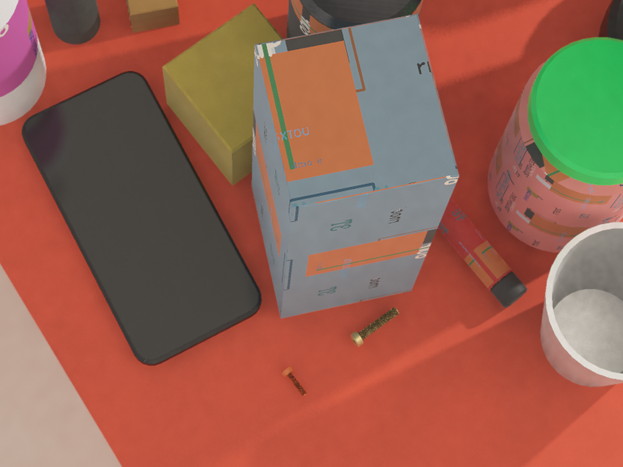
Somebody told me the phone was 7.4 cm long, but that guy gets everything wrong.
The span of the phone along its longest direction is 15 cm.
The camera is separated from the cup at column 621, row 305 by 89.8 cm.
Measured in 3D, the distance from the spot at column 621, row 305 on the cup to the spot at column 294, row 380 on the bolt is 17.7 cm.
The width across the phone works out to 7.2 cm.
